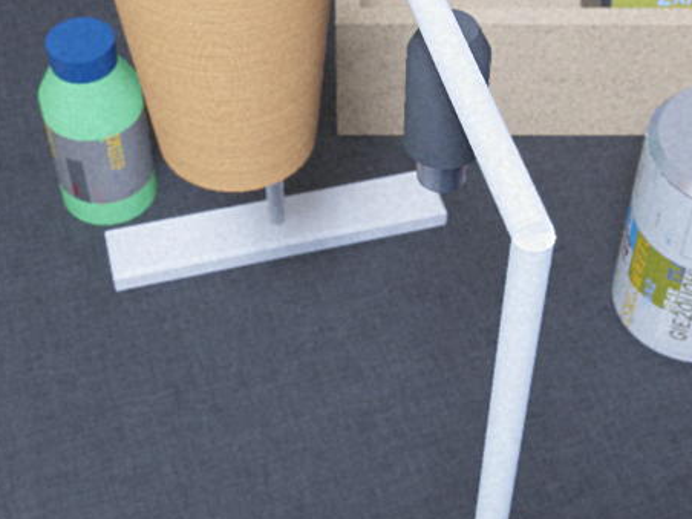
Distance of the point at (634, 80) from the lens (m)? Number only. 0.678
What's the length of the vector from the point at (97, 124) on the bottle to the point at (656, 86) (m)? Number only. 0.275
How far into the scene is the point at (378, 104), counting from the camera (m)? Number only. 0.693
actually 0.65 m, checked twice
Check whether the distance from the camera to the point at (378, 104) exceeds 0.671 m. No
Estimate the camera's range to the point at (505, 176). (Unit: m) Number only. 0.238
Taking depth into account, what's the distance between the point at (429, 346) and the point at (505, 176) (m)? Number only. 0.351
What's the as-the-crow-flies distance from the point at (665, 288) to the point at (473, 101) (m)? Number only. 0.319
